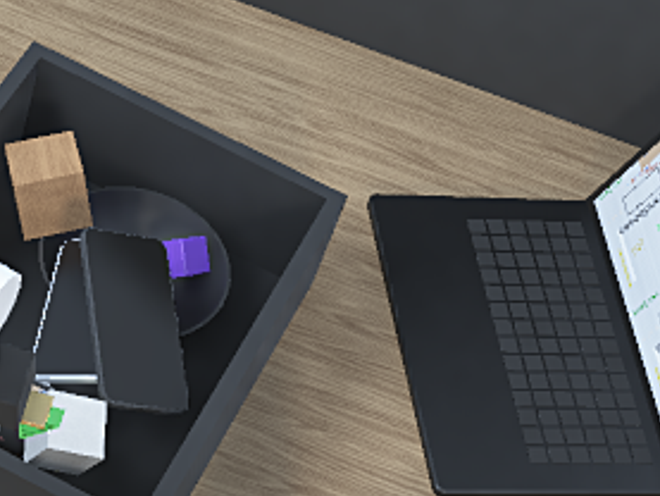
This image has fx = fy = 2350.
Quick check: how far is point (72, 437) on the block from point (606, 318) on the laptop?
0.58 m.

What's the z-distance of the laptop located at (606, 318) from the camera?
2.11 m.

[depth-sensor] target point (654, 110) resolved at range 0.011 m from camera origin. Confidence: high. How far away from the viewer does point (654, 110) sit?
That 0.011 m doesn't fit this picture. I'd estimate 2.24 m.

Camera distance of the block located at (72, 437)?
1.74 m.

